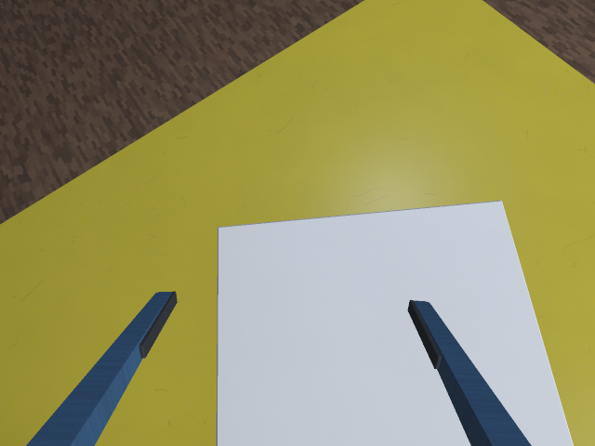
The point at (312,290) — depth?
It's roughly 0.162 m from the lens.

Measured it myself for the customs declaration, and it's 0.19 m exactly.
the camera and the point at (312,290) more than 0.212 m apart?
no

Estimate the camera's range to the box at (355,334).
It's 0.181 m away.

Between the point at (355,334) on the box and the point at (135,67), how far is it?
I get 1.485 m.

